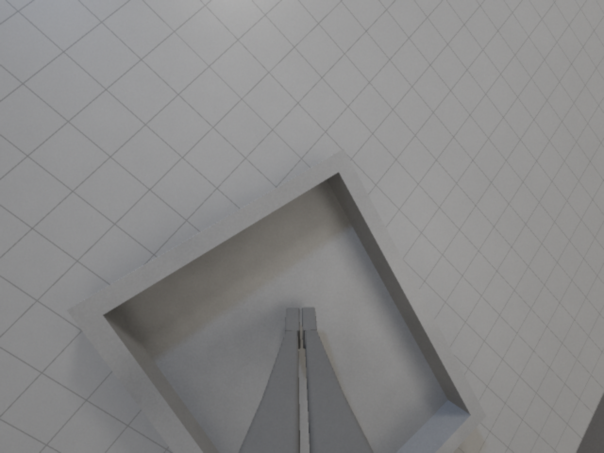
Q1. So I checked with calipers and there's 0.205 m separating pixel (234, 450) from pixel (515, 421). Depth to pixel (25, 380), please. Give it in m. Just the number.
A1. 0.136

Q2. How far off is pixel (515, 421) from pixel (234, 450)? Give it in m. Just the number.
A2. 0.205

